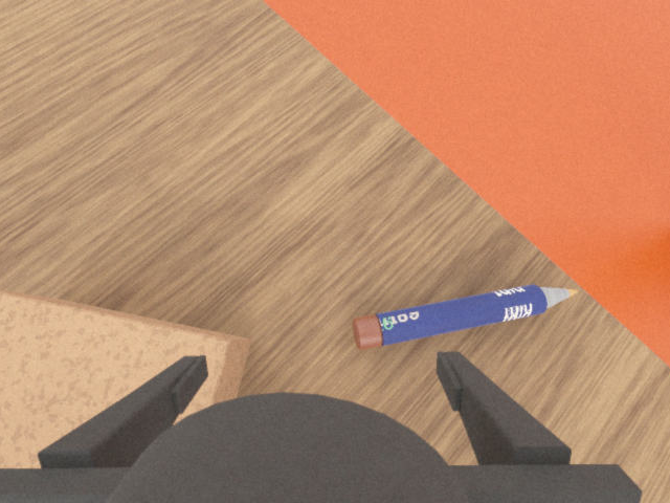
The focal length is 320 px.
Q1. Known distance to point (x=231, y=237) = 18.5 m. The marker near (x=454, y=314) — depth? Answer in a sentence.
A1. I'd say 16.4 cm.

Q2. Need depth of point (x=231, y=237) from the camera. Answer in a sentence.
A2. About 18.5 cm, going by the photo. Is 18.5 m a typo?

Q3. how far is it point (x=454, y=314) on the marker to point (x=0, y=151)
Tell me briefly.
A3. About 27.1 cm.

